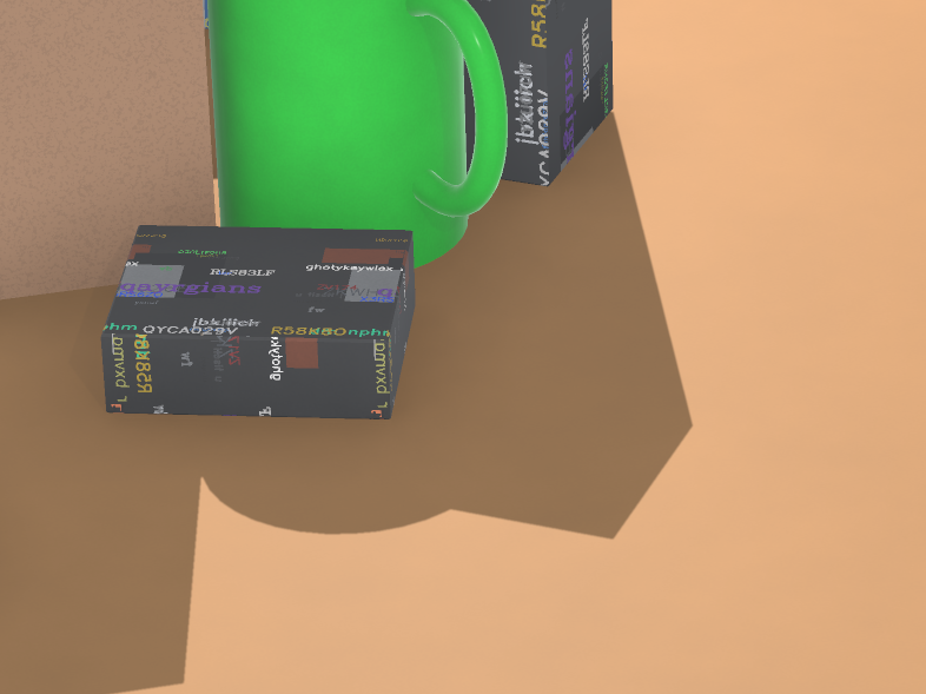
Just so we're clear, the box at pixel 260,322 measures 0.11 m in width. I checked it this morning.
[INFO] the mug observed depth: 1.64 m
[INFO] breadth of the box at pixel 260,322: 0.11 m
